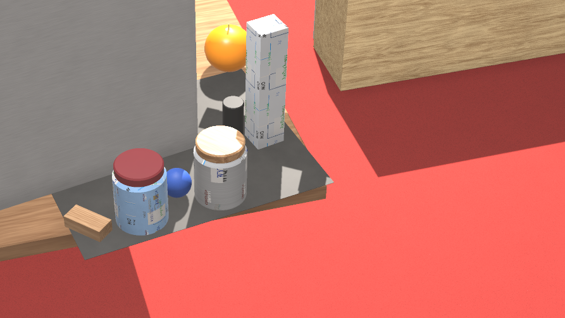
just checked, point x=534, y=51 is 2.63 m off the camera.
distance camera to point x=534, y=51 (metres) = 2.63
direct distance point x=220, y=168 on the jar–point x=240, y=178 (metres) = 0.04
